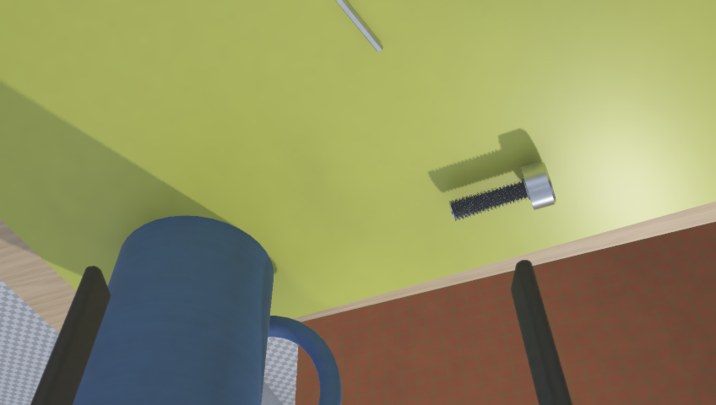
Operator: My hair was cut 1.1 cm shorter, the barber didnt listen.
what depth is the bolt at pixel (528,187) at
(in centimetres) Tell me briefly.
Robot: Estimated at 26.7 cm.
